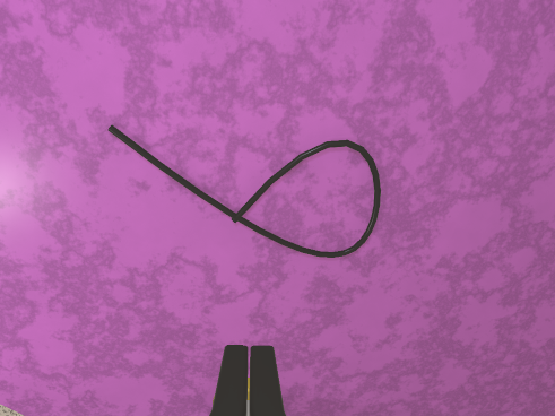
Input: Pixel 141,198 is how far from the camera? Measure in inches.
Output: 14.9 inches
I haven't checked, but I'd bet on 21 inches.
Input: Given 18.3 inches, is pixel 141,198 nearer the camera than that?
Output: yes
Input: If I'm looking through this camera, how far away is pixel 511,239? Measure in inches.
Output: 18 inches
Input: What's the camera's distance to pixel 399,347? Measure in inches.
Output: 19.9 inches
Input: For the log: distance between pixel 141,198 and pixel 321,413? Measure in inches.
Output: 15.9 inches
